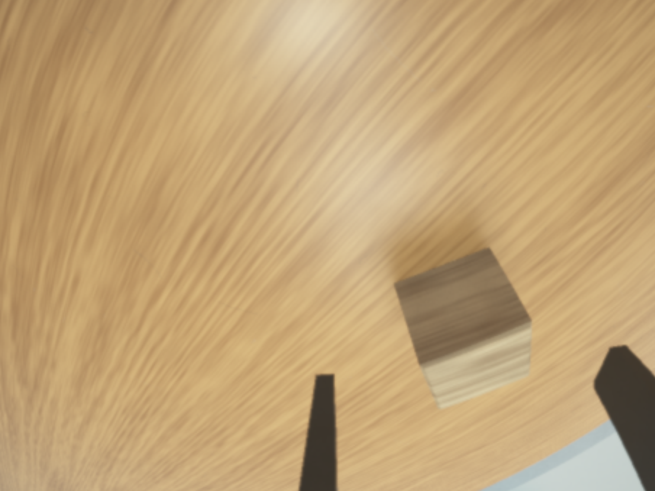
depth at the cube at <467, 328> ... 13.7 cm.
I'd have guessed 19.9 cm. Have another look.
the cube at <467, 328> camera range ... 13.7 cm.
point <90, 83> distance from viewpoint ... 9.9 cm.
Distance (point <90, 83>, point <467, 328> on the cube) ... 15 cm.
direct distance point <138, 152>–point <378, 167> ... 7.9 cm.
